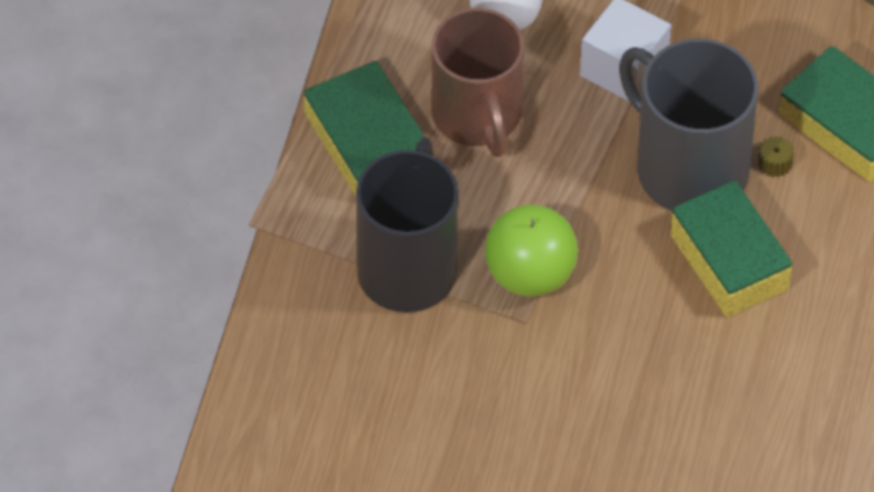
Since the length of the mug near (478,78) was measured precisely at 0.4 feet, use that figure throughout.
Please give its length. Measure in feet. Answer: 0.4 feet
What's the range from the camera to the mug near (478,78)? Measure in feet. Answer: approx. 15.6 feet
